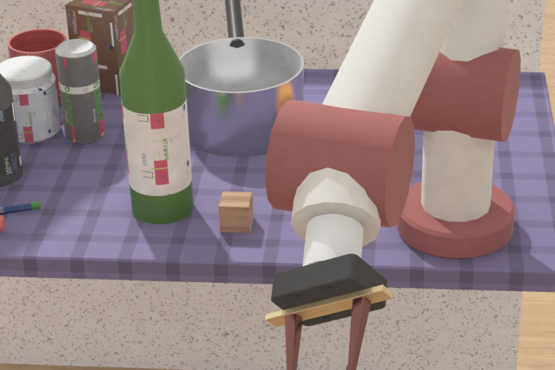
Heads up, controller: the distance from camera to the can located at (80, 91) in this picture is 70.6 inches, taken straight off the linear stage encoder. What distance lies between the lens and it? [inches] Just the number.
70.6
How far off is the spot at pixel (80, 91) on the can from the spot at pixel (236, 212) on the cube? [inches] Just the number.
12.2
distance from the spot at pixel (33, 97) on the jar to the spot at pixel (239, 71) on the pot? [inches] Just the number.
11.5
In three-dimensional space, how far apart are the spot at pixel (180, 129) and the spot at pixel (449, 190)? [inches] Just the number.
12.6
